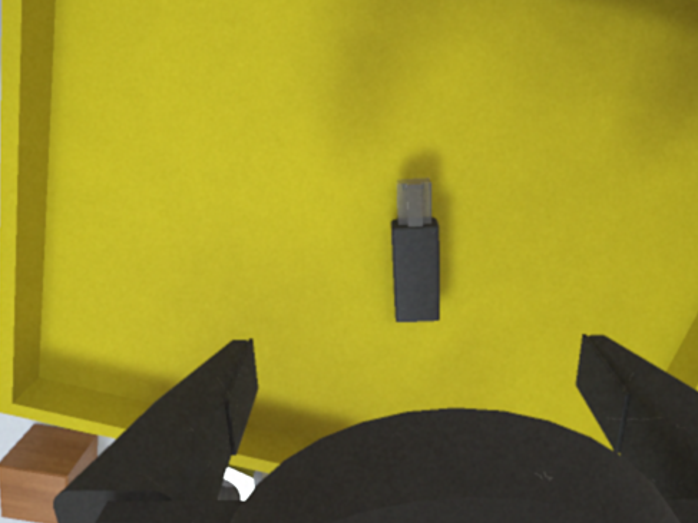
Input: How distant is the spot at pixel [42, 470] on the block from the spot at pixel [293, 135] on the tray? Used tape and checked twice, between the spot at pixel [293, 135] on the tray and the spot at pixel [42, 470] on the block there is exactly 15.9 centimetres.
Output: 15.9 centimetres
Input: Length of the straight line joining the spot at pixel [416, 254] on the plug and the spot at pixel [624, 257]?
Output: About 7.5 centimetres
